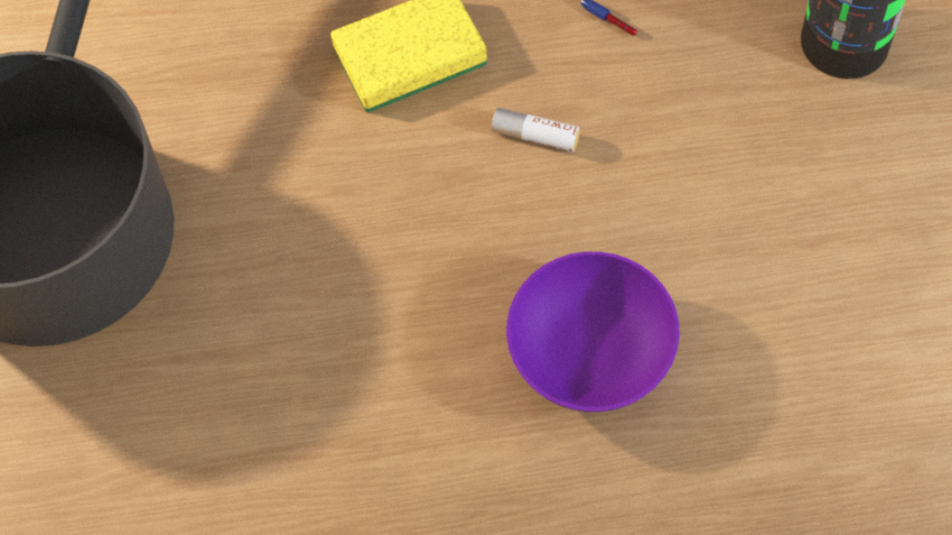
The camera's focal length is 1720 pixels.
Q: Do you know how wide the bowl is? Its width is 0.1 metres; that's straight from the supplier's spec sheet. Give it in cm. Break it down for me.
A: Actual size = 10.0 cm (your figure)
No estimate is needed, so the answer is 10.0 cm.
